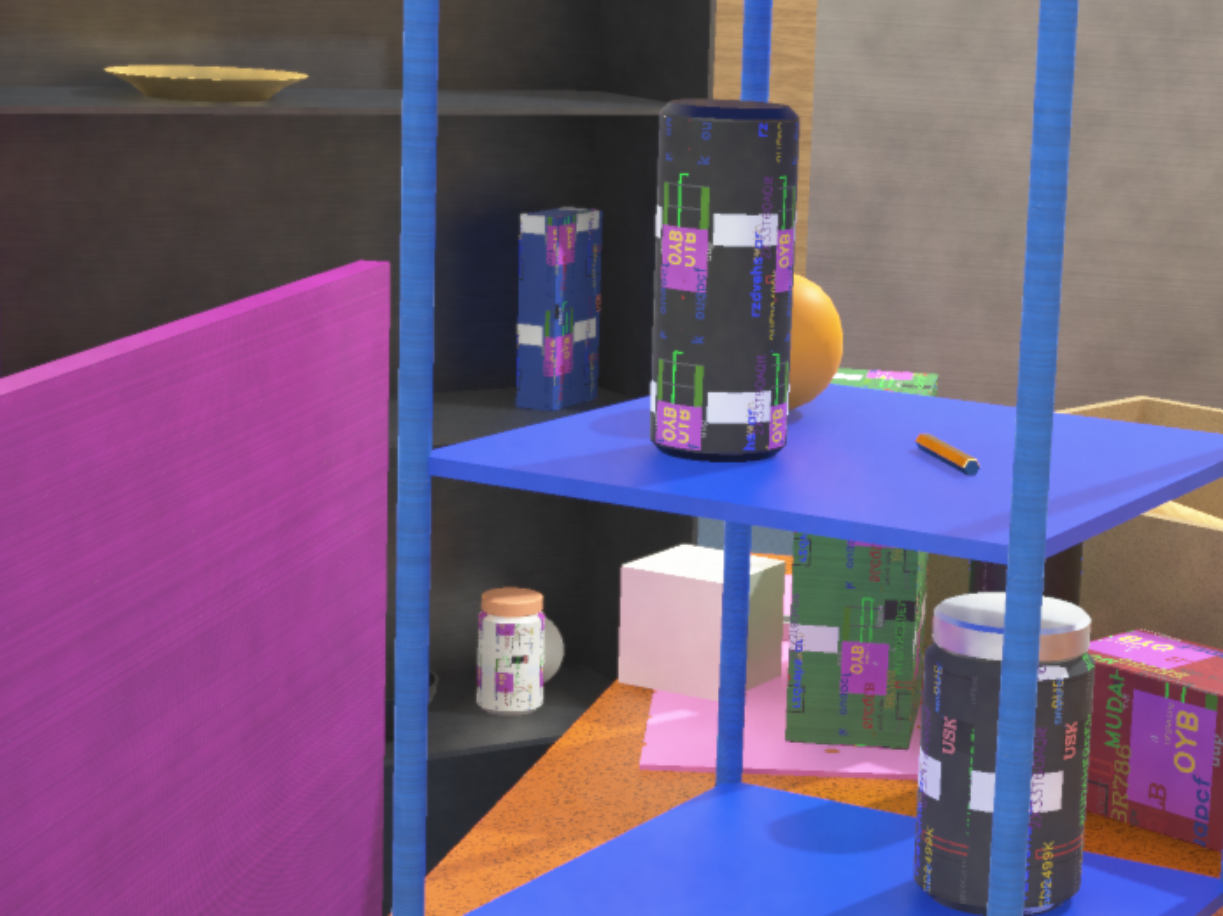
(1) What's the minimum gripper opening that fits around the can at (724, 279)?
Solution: About 5.1 cm.
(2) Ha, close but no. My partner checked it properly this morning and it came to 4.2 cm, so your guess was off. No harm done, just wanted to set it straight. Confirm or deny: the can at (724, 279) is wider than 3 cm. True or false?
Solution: true
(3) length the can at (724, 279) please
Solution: 11 cm end to end.
